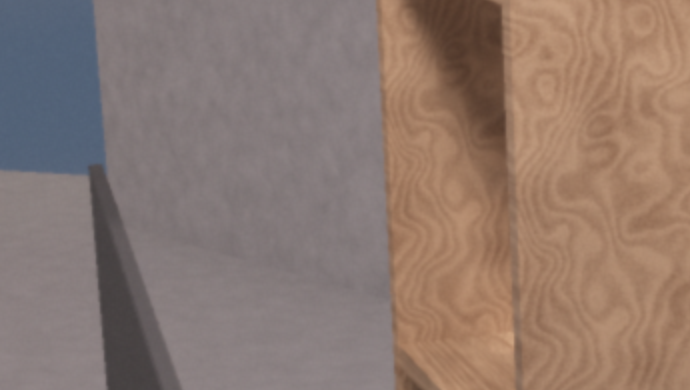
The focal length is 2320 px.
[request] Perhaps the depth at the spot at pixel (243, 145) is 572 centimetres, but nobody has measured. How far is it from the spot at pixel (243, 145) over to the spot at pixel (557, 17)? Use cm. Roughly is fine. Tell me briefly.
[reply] The distance is about 473 centimetres.
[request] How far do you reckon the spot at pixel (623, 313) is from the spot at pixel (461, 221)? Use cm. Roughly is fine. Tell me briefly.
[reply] Looks like 29 centimetres.
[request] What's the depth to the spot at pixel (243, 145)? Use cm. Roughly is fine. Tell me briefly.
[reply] Estimated at 591 centimetres.
